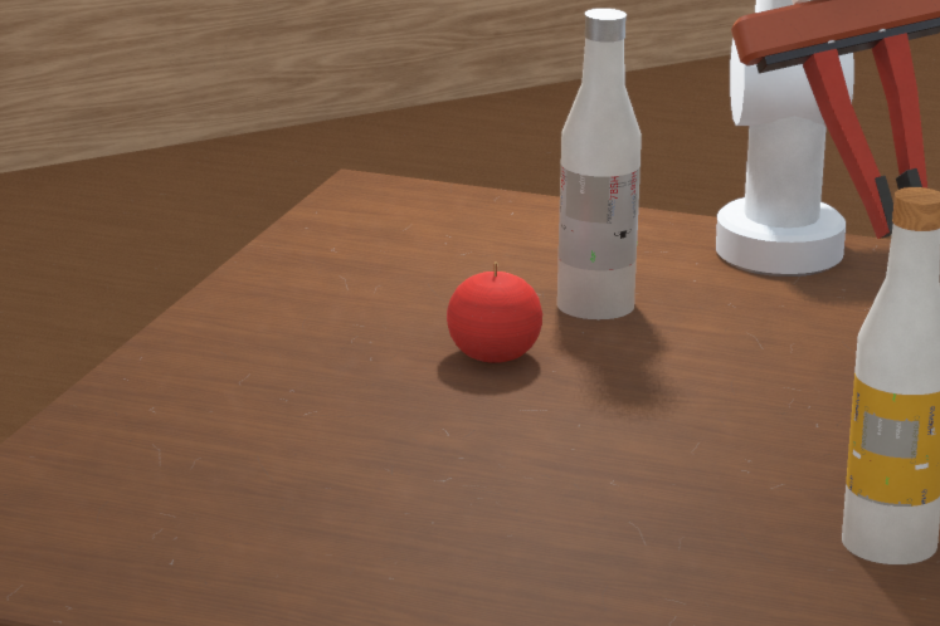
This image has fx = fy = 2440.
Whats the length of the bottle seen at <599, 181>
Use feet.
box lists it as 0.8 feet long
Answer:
0.8 feet.
